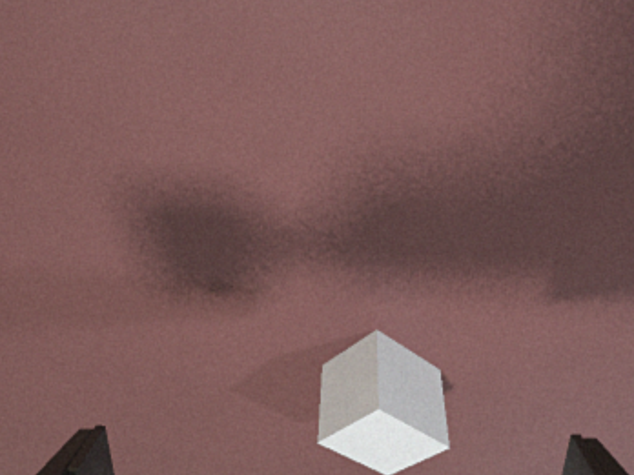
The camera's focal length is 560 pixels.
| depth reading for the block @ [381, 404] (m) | 0.18 |
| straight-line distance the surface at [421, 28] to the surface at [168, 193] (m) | 0.08 |
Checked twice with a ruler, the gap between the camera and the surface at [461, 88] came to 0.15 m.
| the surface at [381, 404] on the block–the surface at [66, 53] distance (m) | 0.14 |
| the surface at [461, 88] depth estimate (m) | 0.15 |
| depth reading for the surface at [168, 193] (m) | 0.18 |
